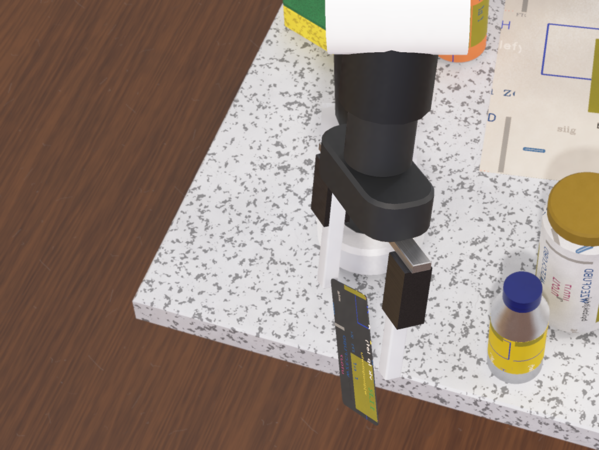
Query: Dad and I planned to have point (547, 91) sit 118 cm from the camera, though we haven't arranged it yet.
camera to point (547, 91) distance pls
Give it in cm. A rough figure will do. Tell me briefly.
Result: The depth of point (547, 91) is 153 cm.
